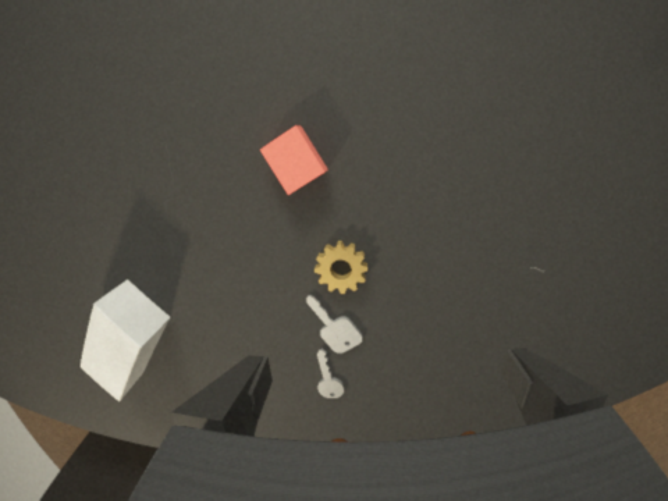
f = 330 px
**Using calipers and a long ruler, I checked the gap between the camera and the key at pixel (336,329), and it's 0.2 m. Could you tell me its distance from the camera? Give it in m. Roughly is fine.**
0.2 m

